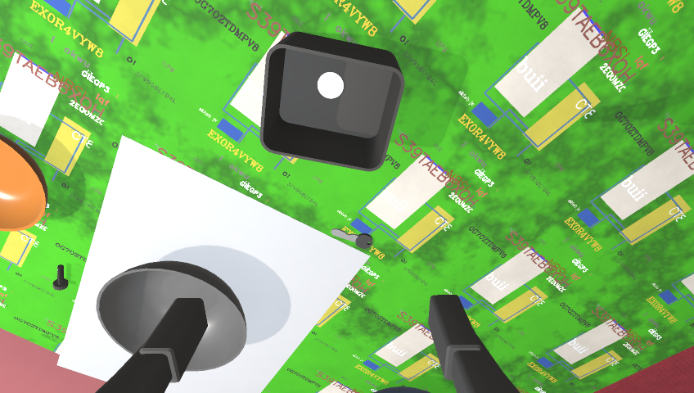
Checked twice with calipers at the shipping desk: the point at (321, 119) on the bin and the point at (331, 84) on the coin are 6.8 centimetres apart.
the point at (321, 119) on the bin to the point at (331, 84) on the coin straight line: 6.8 centimetres
